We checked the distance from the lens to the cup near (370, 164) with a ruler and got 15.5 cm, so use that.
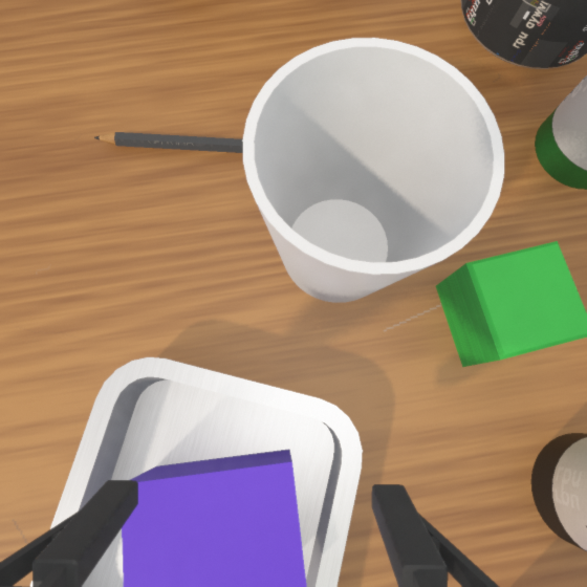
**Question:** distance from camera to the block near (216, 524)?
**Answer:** 11.8 cm

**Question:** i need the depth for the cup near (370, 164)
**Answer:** 15.5 cm

